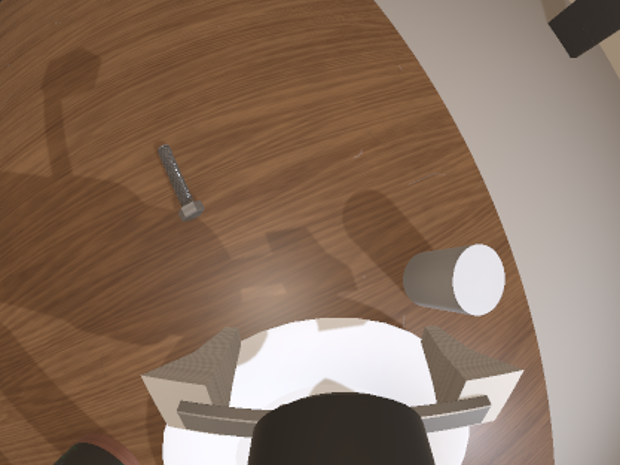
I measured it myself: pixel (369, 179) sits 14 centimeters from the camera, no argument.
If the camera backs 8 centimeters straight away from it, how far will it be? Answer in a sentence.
That comes to 22 centimeters.
